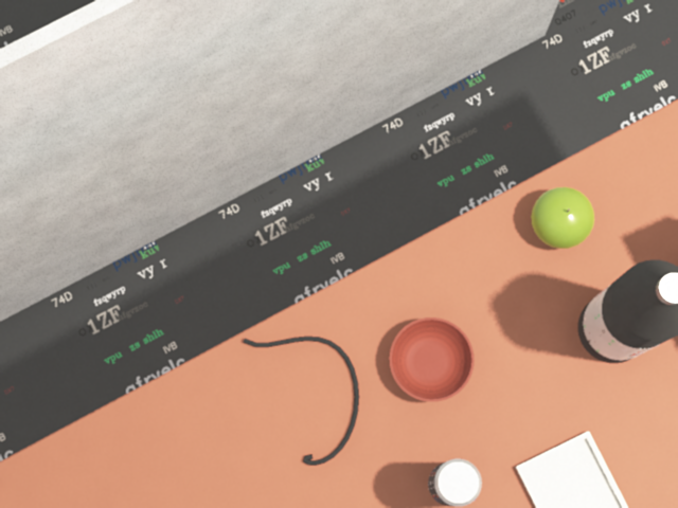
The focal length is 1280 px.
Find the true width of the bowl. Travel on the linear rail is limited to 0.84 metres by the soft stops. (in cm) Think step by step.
Depth ≈ 157.3 cm
Endpoints: (390, 359), (474, 359)
Span in pixels = 474 - 390 = 84 px
Actual span = depth × span in pixels / focal length = 157.3 × 84 / 1280 = 10.3 cm
